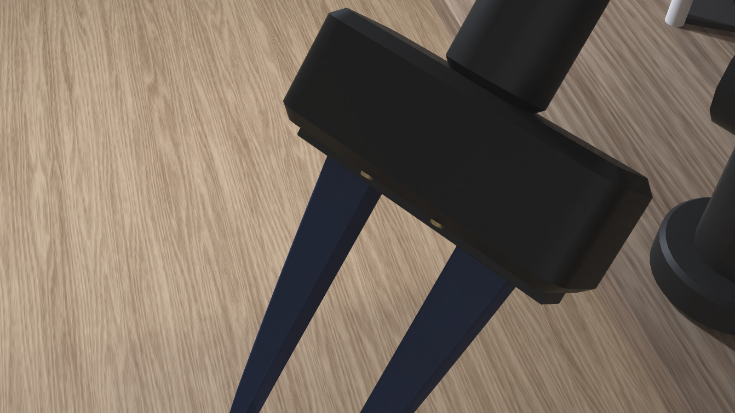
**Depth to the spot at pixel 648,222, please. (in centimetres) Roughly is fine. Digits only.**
85

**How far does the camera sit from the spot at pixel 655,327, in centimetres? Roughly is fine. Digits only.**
76

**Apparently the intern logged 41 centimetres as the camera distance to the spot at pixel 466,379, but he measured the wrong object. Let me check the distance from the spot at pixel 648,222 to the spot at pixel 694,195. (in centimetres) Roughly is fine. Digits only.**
6

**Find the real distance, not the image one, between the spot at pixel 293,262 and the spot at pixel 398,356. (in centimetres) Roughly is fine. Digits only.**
6

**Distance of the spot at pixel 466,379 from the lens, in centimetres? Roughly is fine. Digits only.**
155

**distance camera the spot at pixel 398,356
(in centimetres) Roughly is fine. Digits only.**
35

